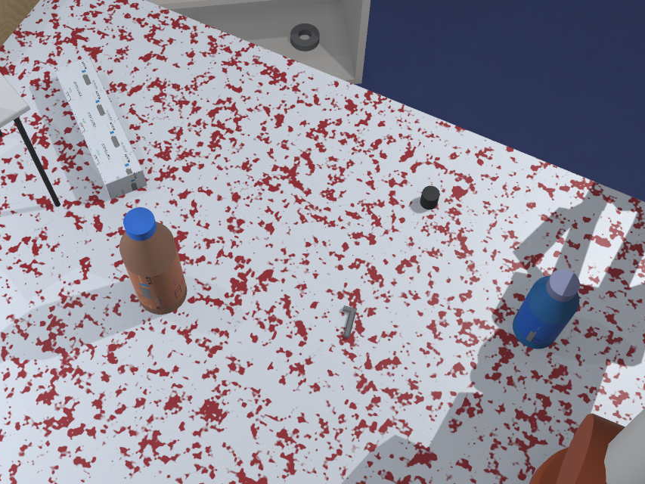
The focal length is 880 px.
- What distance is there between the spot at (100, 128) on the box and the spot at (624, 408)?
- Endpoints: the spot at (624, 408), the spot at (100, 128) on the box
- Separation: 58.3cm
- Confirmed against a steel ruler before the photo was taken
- 58.3cm
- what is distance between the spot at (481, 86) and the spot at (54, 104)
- 110.2cm
